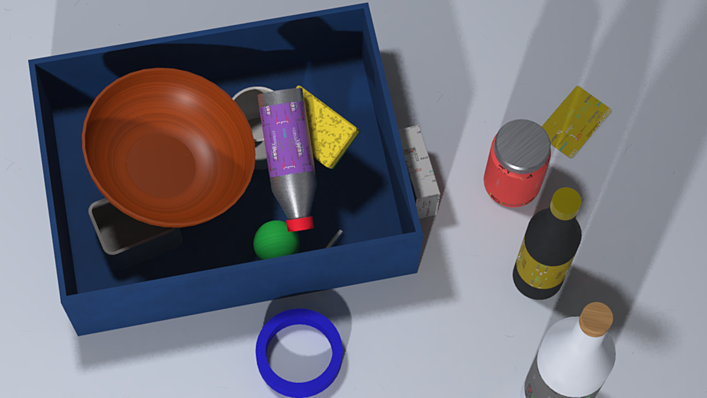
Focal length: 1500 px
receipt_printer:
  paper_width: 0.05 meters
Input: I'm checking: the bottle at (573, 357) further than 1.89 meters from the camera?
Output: No
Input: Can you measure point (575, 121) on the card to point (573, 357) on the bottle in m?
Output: 0.43 meters
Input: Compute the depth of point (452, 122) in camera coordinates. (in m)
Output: 1.84 meters
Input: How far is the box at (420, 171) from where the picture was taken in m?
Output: 1.74 meters
